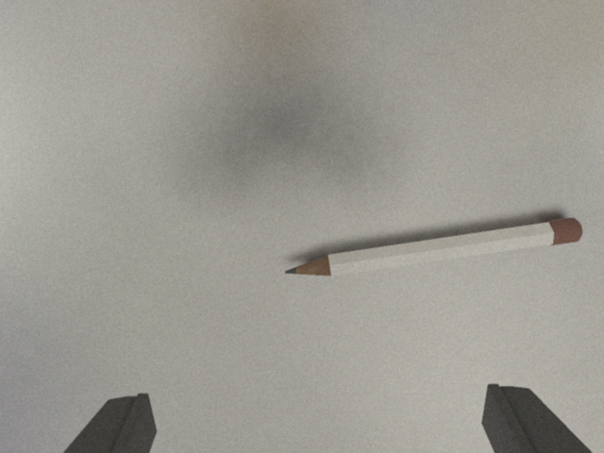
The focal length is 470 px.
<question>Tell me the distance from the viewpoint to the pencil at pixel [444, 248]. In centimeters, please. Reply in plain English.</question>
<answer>The pencil at pixel [444, 248] has a depth from the camera of 15 cm.</answer>
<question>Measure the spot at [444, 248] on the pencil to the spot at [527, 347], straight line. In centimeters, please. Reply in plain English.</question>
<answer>The spot at [444, 248] on the pencil and the spot at [527, 347] are 6 cm apart.</answer>
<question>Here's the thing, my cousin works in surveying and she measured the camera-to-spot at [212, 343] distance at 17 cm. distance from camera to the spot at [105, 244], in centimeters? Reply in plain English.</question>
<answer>Relative to the camera, the spot at [105, 244] sits at a depth of 15 cm.</answer>
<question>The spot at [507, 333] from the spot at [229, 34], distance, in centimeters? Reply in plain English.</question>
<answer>Straight-line distance, the spot at [507, 333] to the spot at [229, 34]: 14 cm.</answer>
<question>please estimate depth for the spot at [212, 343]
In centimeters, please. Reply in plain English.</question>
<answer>The camera is separated from the spot at [212, 343] by 17 cm.</answer>
